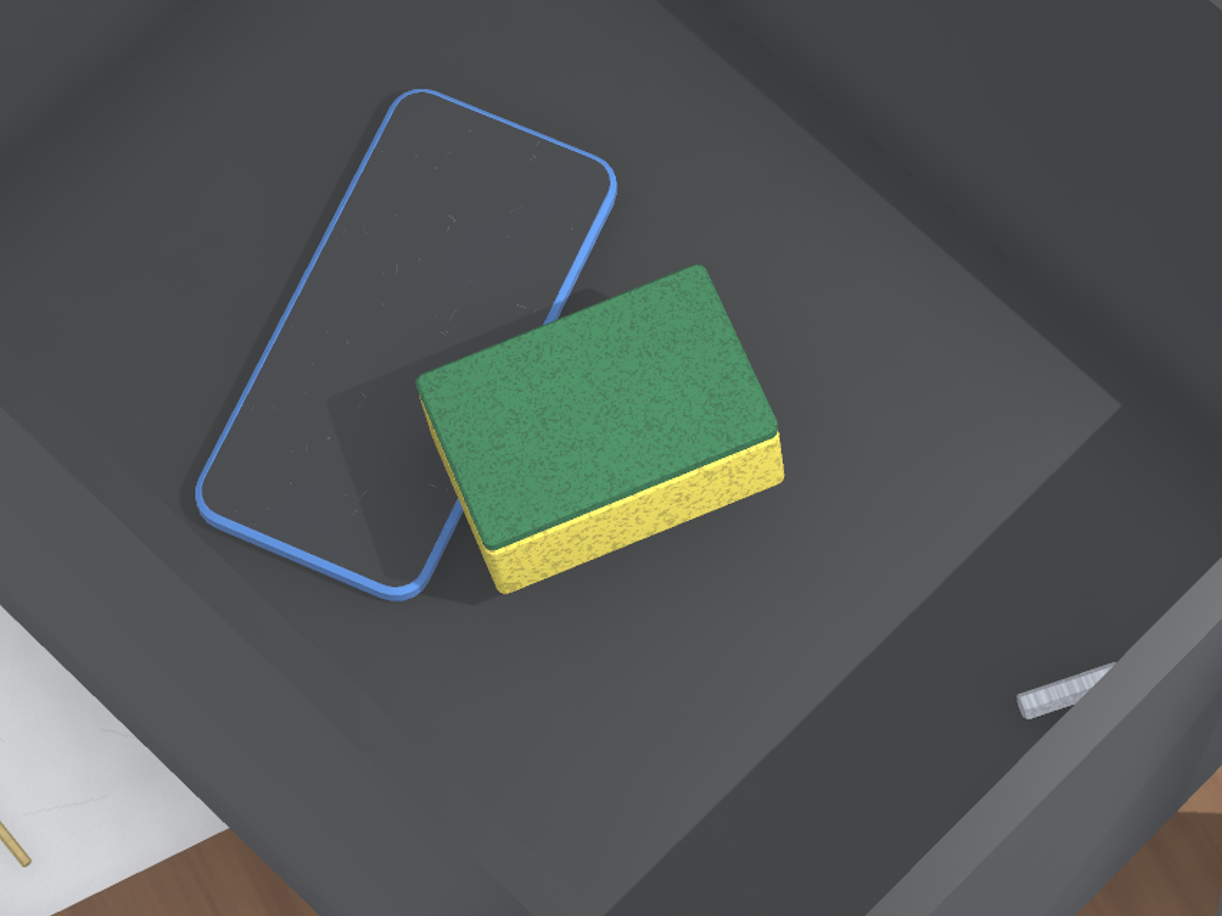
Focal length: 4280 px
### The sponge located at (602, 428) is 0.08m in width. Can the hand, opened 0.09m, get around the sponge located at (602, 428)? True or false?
true

